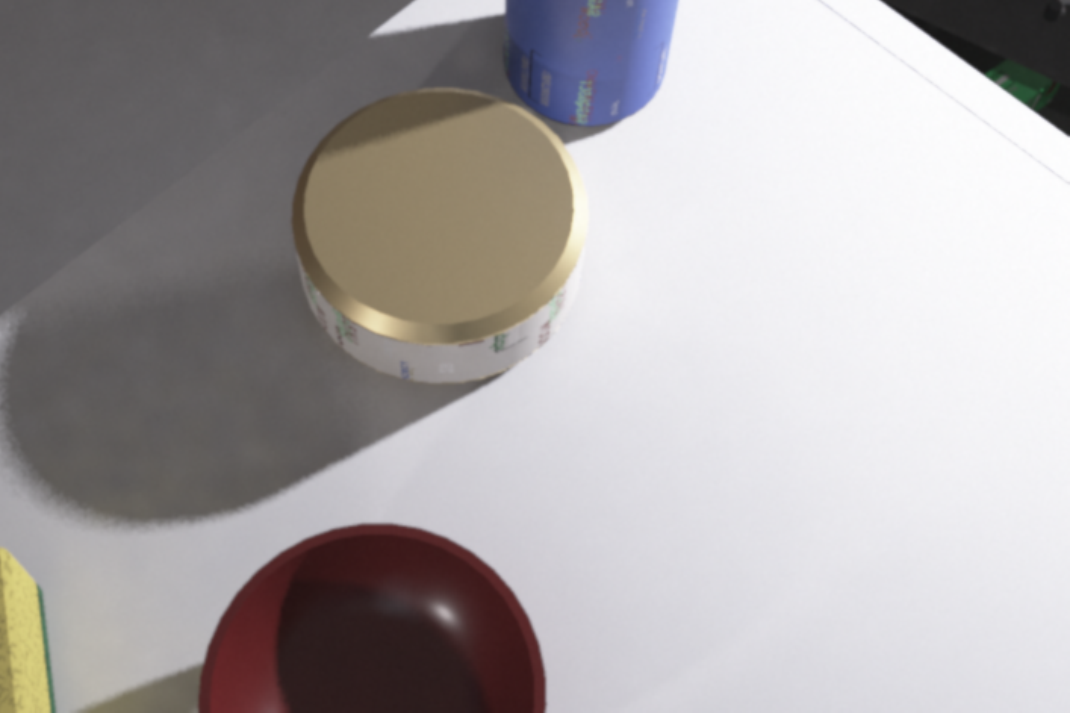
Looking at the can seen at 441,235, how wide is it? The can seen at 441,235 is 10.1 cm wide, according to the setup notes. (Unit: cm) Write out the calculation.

Real size = 10.1 cm (your figure)
Answer: 10.1 cm
